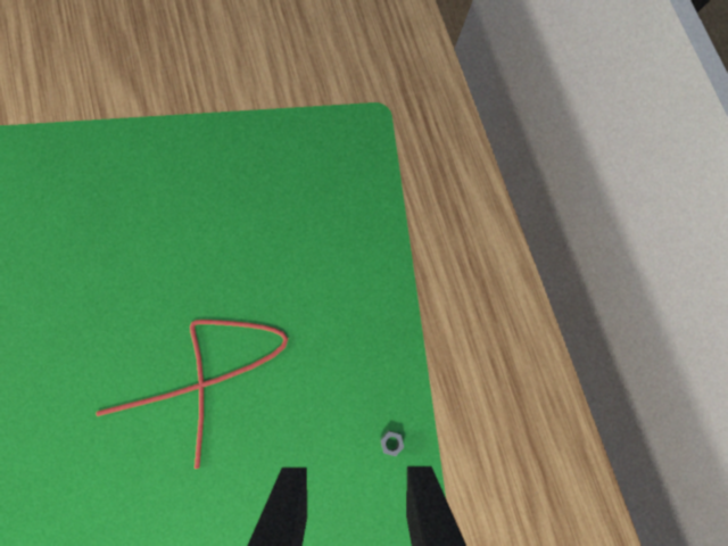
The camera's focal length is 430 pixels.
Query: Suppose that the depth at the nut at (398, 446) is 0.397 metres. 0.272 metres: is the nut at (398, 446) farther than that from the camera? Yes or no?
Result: Yes.
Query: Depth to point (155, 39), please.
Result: 0.479 metres.
